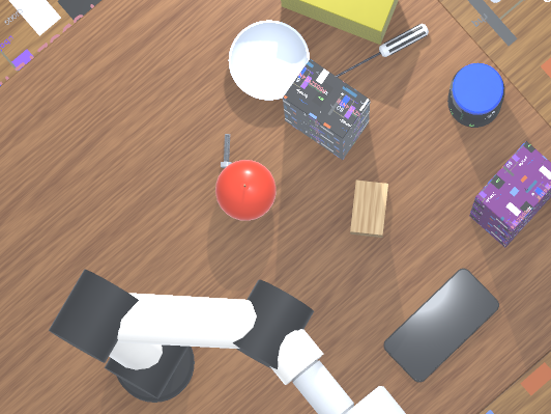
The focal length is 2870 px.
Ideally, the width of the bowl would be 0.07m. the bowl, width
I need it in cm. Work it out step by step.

Distance: about 381.6 cm
Edge pixels: (236, 37), (294, 78)
Size in the image = sqrt((294 - 236)^2 + (78 - 37)^2) = 71 px
Real size = distance * size in the image / focal length = 381.6 * 71 / 2870 = 9.4 cm
